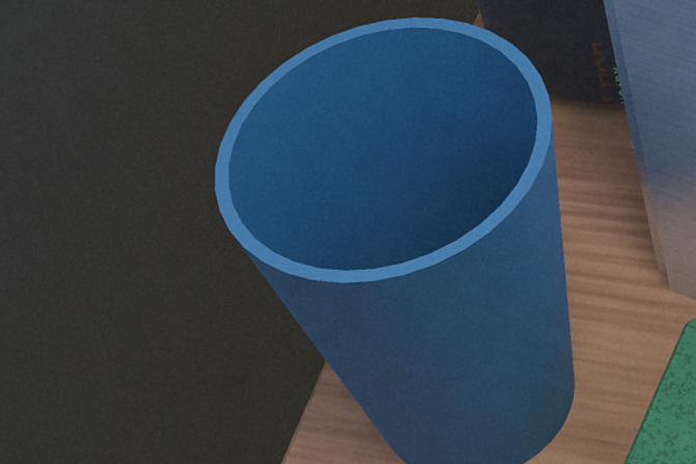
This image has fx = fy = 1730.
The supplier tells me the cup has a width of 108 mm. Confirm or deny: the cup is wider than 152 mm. no
